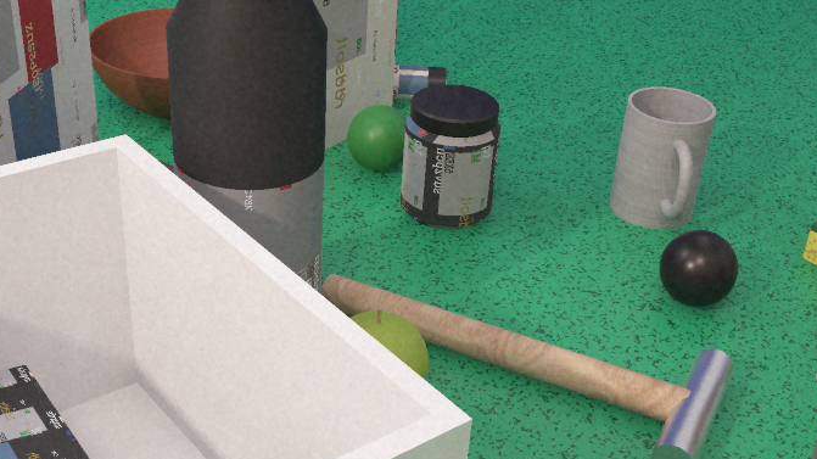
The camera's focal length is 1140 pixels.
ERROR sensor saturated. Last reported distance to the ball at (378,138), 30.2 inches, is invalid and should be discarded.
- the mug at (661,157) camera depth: 35.6 inches
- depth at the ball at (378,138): 37.6 inches
